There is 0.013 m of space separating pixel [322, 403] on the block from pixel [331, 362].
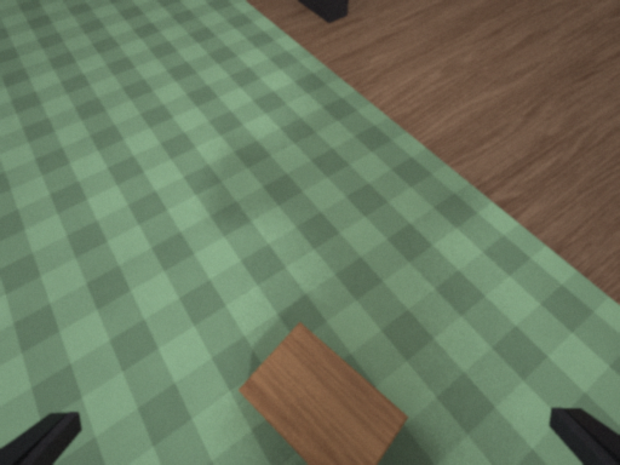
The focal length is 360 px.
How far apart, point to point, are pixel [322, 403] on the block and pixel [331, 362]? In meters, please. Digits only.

0.013

